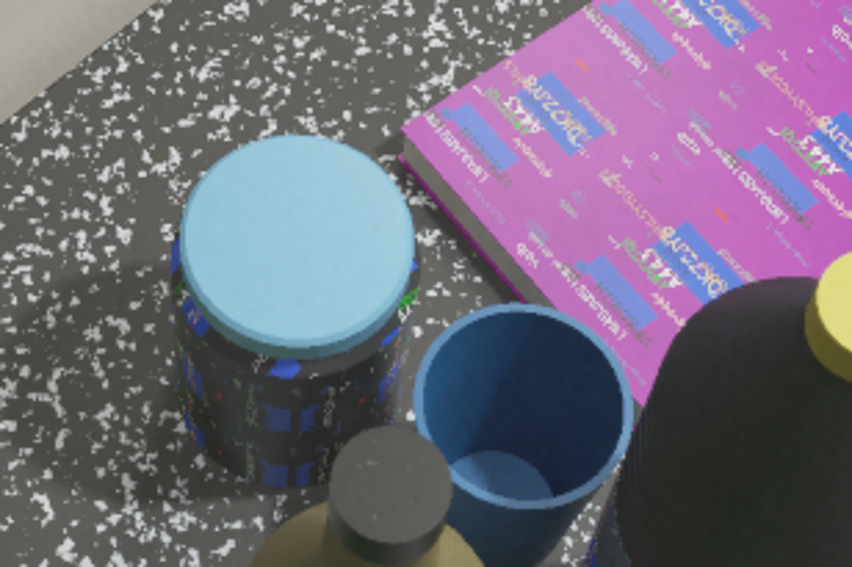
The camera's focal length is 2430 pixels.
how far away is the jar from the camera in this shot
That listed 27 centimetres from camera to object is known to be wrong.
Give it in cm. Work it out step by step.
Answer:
True size: about 8.1 cm
Edges: (172, 312), (413, 312)
Apparent size = 413 - 172 = 241 px
Distance from the camera = focal length * true size / apparent size = 2430 * 8.1 / 241 = 81.7 cm
